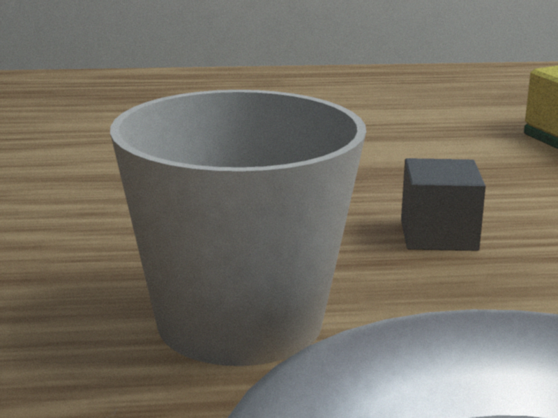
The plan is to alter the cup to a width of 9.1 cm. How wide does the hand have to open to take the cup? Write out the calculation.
Distance from the camera ~ 34.2 cm
Opposite edges: (133, 228), (344, 228)
Size in pixels = 344 - 133 = 211 px
Focal length ~ 1000 px
True size = distance from the camera * size in pixels / focal length = 34.2 * 211 / 1000 = 7.2 cm
